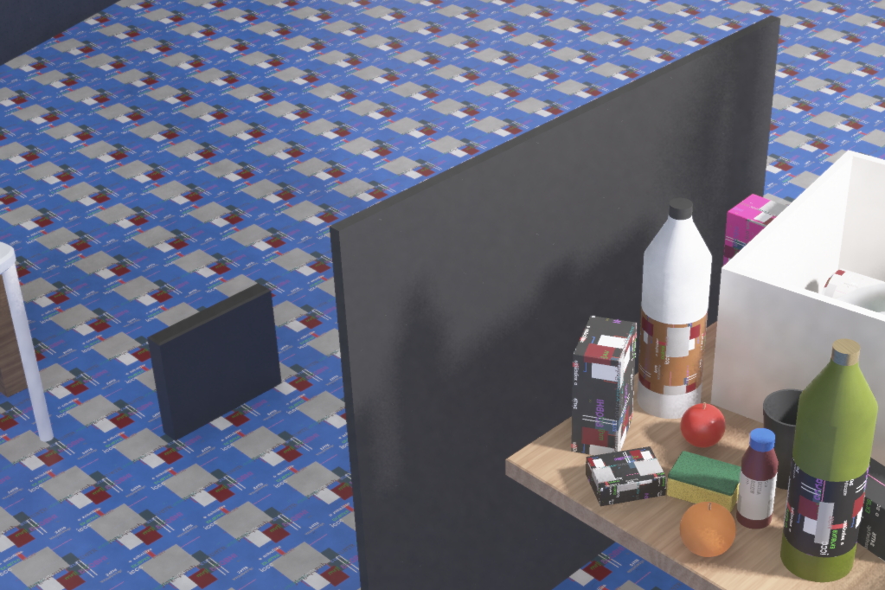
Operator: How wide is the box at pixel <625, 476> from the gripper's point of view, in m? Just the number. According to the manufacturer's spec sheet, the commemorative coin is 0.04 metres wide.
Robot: 0.1
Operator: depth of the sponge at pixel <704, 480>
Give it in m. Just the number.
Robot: 1.92
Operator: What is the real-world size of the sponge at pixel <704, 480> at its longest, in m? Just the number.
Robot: 0.09
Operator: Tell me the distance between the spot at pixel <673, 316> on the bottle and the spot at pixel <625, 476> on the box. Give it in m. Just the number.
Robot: 0.22
